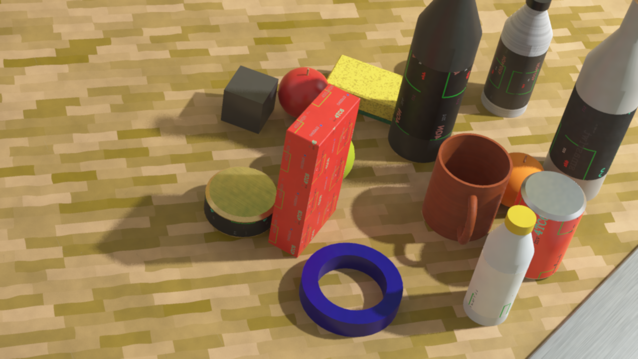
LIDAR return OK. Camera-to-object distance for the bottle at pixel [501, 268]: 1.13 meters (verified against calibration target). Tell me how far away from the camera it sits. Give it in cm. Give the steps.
Distance ≈ 113.0 cm (from the question)
Answer: 113.0 cm
